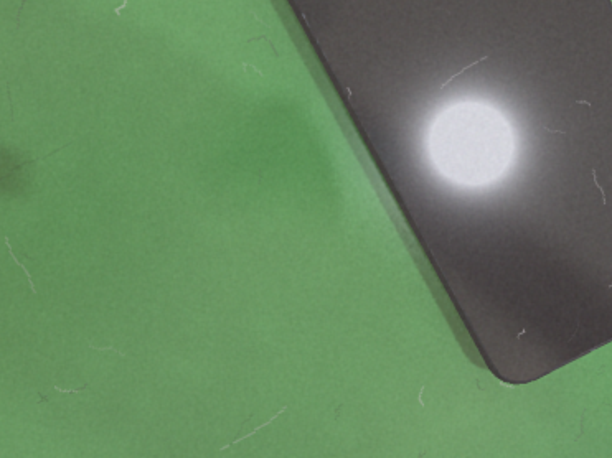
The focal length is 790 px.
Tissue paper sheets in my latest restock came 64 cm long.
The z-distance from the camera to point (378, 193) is 22 cm.
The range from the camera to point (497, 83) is 20 cm.
